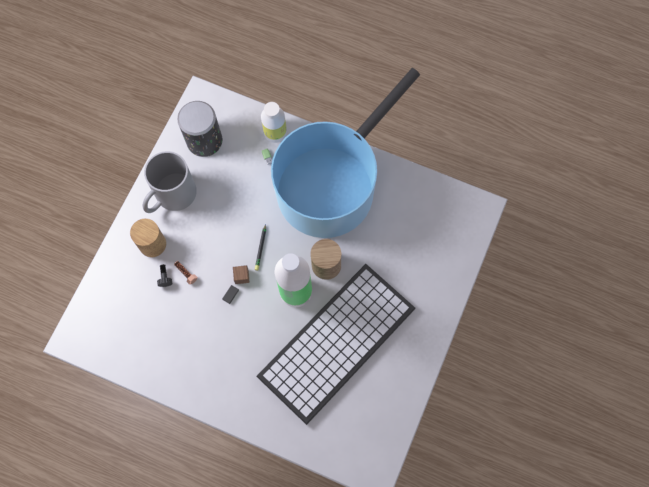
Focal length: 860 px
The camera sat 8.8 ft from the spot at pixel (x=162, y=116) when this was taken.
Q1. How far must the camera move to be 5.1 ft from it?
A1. 3.7 ft

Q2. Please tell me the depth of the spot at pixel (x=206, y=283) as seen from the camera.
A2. 5.5 ft

